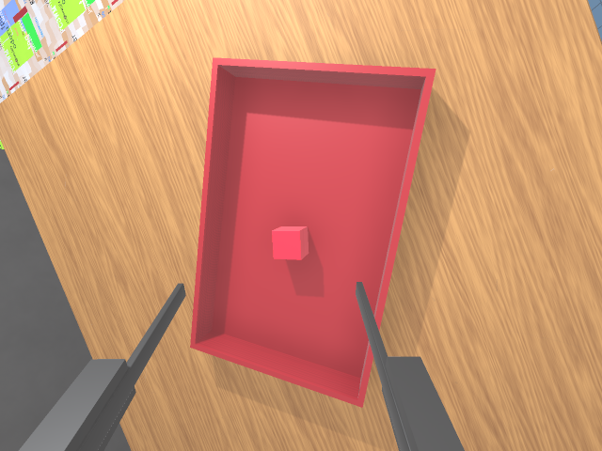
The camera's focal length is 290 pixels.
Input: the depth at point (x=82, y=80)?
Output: 14.2 in
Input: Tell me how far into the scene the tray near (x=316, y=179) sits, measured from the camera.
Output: 11.5 in
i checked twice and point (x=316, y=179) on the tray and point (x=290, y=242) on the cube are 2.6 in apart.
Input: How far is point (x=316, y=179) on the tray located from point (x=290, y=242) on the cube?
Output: 2.6 in
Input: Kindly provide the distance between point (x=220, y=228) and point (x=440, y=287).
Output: 8.9 in
